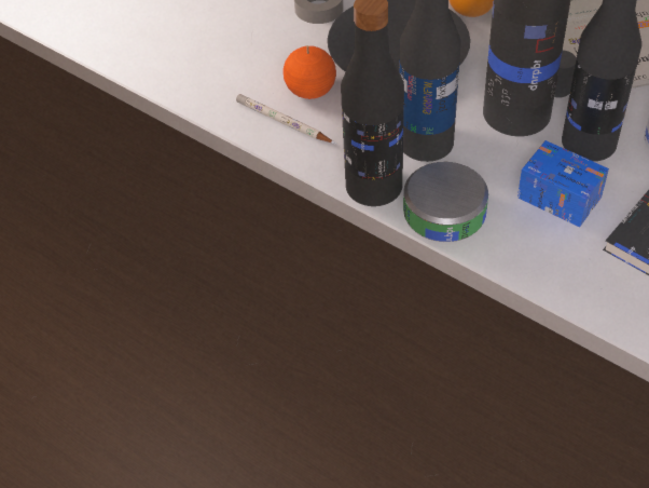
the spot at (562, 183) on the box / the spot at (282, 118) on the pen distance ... 32 centimetres.
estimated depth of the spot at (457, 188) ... 99 centimetres.
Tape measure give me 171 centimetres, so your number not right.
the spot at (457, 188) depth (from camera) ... 171 centimetres.
